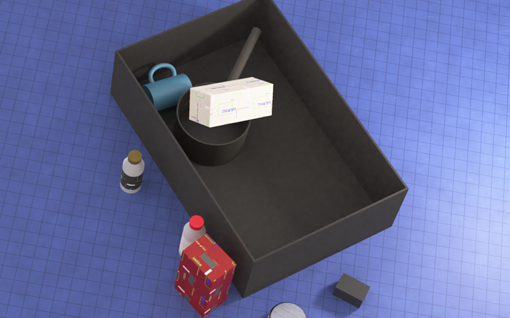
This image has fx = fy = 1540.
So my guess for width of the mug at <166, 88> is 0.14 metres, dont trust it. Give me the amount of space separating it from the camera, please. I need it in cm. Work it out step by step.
Actual size ≈ 9.1 cm
Edge pixels: (148, 74), (179, 99)
Apparent size = √((179 - 148)² + (99 - 74)²) = 40 px
Depth = focal length · actual size / apparent size = 1540 · 9.1 / 40 = 350.4 cm
